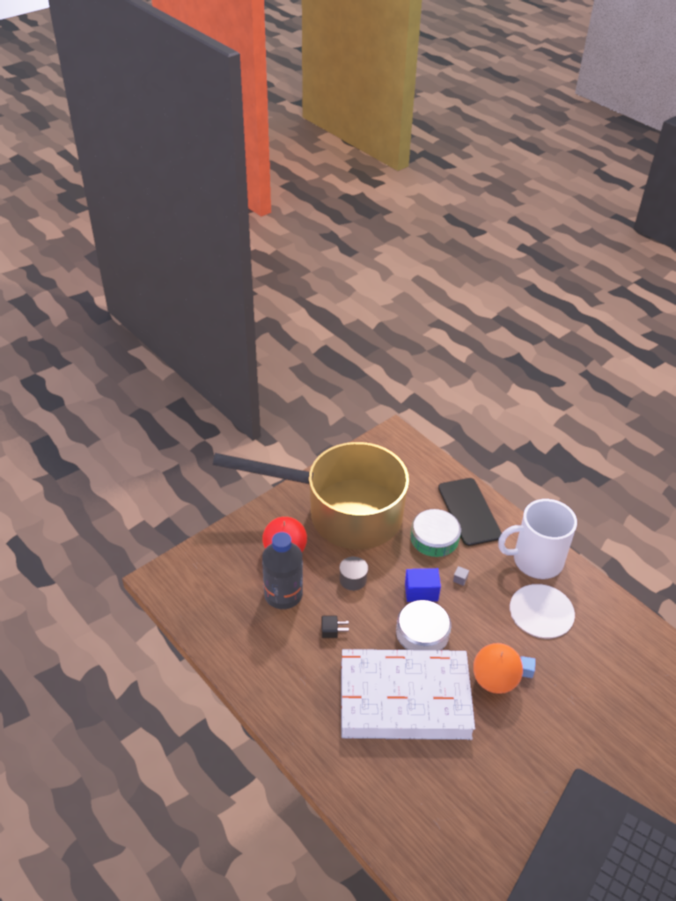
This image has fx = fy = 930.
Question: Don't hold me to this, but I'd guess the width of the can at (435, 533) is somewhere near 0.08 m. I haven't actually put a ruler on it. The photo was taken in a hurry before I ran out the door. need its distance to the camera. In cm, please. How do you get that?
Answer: True span ≈ 8.4 cm
Edge pixels: (410, 533), (459, 533)
Apparent span = 459 - 410 = 49 px
Depth = focal length * true span / apparent span = 930 * 8.4 / 49 = 159.4 cm
